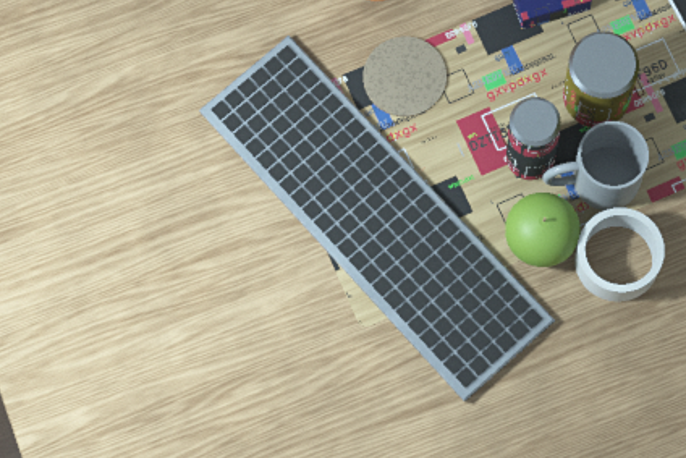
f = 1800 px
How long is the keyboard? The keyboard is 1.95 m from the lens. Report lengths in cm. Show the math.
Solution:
Depth ~ 195.0 cm (given)
Opposite edges: (245, 72), (508, 360)
Apparent size = sqrt((508 - 245)**2 + (360 - 72)**2) = 390 px
True size = depth * apparent size / focal length = 195.0 * 390 / 1800 = 42.2 cm
